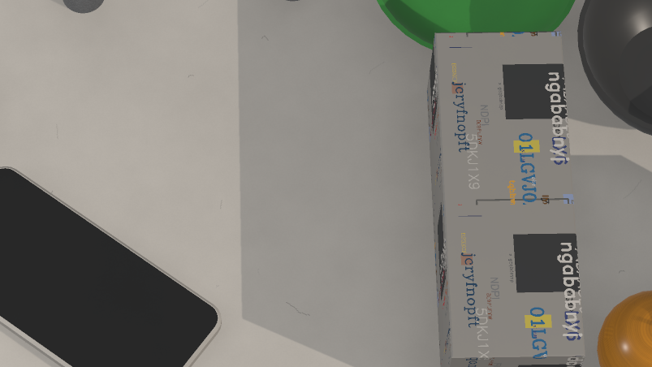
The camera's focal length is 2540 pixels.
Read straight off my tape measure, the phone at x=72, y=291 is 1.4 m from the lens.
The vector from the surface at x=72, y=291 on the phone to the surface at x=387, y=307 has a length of 0.2 m.
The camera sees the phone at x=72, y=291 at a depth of 1.4 m.
